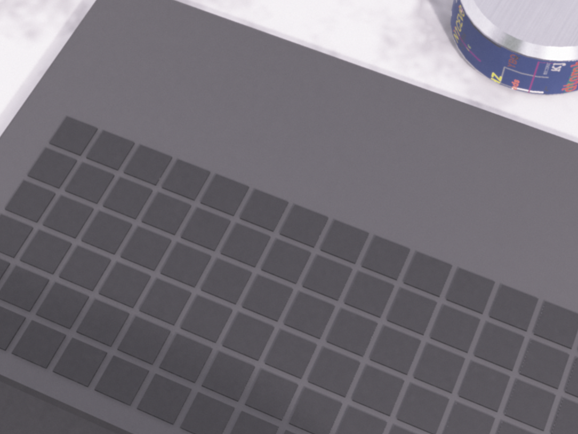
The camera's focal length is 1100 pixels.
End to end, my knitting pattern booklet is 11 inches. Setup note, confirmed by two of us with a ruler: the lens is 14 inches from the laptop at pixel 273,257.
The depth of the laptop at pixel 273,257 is 14 inches.
